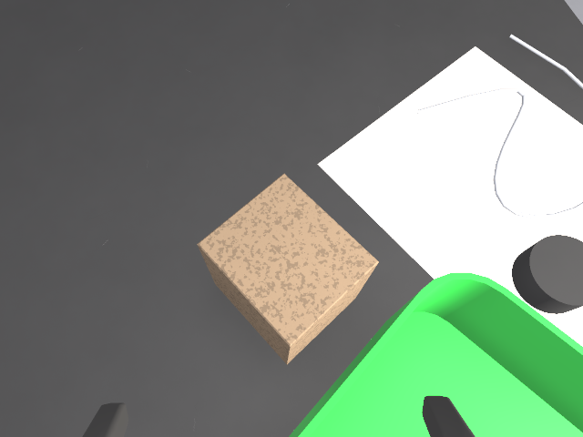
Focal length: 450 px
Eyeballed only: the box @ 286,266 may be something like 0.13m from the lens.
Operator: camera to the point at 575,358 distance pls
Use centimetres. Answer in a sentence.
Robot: The point at 575,358 is at a depth of 26 cm.
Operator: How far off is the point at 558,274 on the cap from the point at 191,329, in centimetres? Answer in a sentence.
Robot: The direct distance between the point at 558,274 on the cap and the point at 191,329 works out to 27.2 cm.
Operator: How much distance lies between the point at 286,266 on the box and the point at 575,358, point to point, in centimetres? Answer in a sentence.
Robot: The direct distance between the point at 286,266 on the box and the point at 575,358 works out to 16.8 cm.
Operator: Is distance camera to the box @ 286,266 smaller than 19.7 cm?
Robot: no
